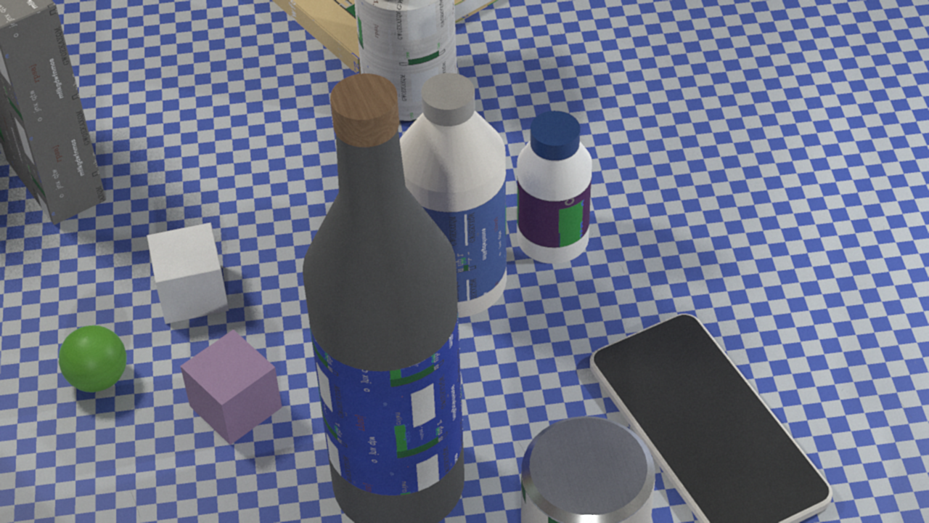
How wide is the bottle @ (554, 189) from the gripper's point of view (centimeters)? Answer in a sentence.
The bottle @ (554, 189) has a width of 4.5 centimetres.
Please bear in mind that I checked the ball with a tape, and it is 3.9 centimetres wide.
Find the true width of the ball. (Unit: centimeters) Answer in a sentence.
The ball measures 3.9 centimetres across.
